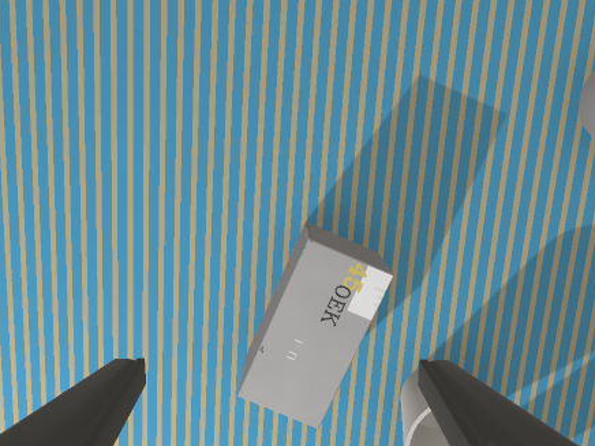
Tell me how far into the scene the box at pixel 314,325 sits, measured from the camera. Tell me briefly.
Its depth is about 36.7 cm.
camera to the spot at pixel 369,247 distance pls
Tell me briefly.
It's about 43.4 cm away.
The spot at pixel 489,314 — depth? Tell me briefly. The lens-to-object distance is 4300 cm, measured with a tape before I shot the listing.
Roughly 44.4 cm. The 4300 cm figure must have the wrong number or unit.
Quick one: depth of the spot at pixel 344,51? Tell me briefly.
I'd say 41.3 cm.
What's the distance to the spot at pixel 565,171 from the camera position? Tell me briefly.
Looks like 42.7 cm.
